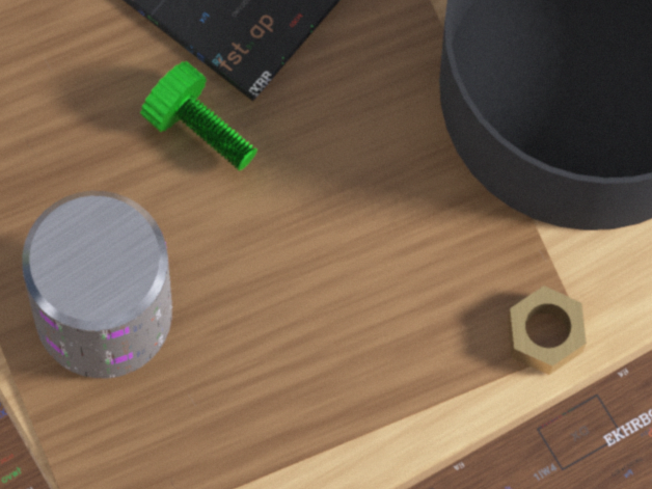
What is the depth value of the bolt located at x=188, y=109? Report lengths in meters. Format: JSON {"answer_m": 1.77}
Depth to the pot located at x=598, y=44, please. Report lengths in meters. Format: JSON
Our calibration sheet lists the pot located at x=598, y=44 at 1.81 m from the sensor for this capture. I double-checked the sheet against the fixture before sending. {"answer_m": 1.81}
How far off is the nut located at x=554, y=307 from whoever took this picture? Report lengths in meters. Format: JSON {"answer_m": 1.76}
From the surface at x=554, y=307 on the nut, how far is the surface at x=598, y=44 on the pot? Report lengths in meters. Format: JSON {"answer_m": 0.16}
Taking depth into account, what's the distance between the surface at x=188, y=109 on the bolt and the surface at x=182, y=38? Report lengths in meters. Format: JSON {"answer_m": 0.05}
